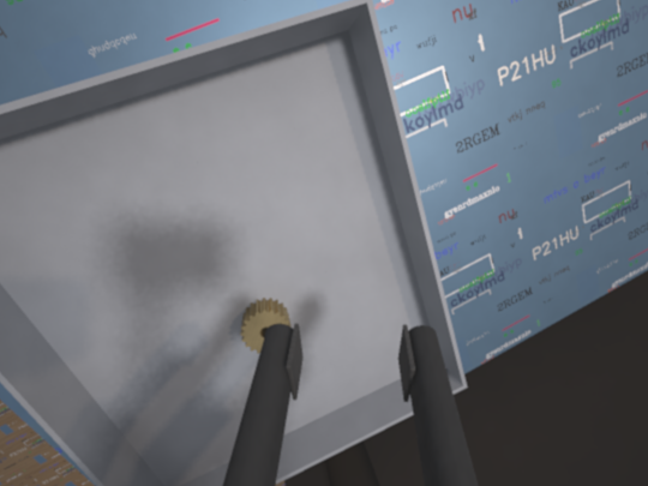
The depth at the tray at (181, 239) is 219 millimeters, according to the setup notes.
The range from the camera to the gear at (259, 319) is 221 millimeters.
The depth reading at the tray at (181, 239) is 219 millimeters.
